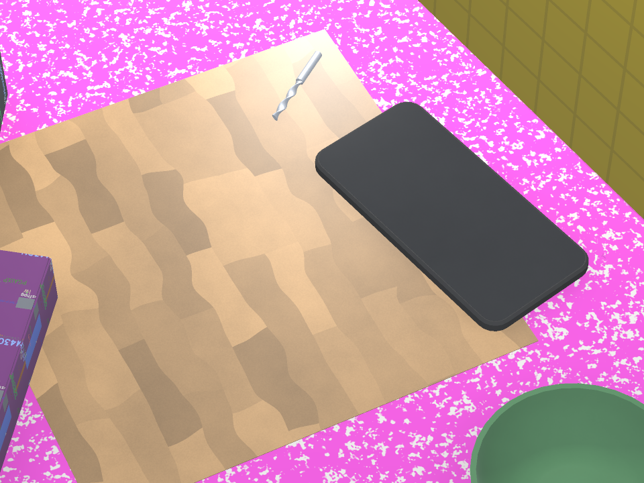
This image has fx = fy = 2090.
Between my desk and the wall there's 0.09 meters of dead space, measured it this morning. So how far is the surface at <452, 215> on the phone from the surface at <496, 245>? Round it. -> 0.03 meters
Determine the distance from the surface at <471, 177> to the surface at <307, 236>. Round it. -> 0.1 meters
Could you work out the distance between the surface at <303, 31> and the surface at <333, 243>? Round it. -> 0.16 meters
